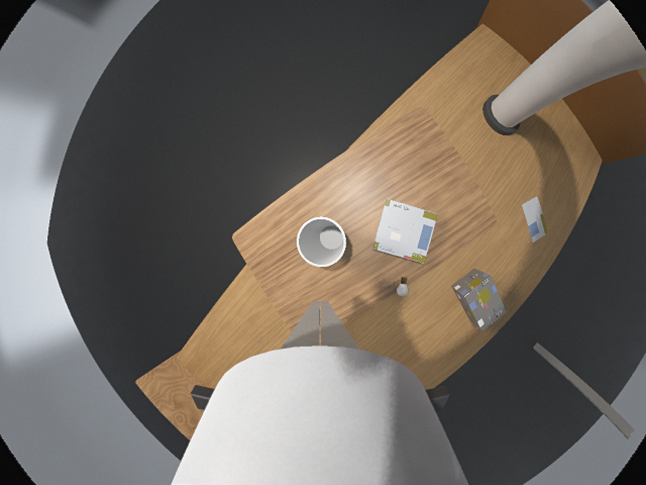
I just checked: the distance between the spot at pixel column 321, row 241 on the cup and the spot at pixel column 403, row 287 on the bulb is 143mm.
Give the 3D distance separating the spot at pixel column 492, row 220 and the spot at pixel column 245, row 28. 1834mm.
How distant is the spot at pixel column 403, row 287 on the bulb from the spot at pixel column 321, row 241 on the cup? 143mm.
